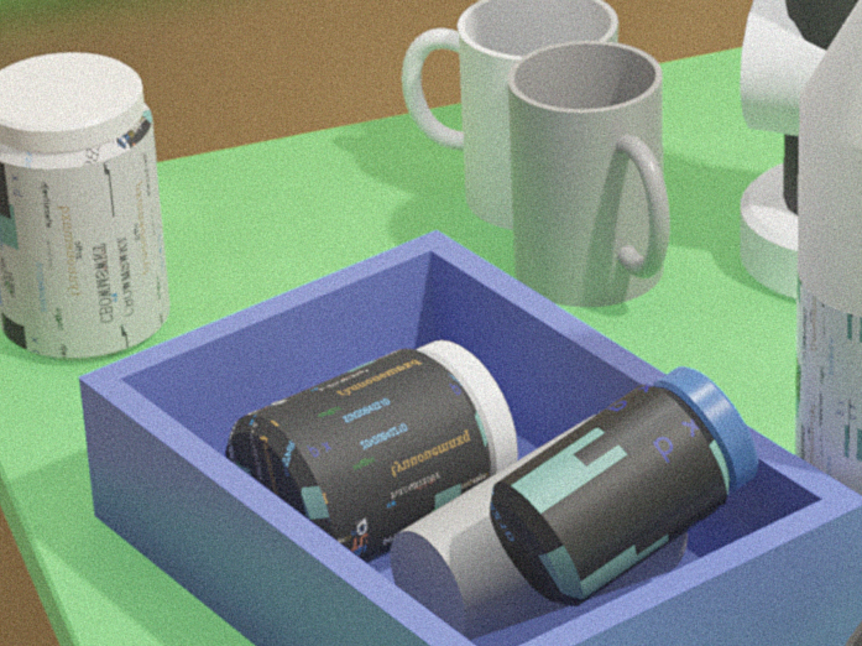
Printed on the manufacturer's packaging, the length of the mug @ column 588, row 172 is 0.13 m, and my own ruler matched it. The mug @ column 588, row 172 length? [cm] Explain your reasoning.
Physical span = 13.0 cm (given)
So the length is 13.0 cm.
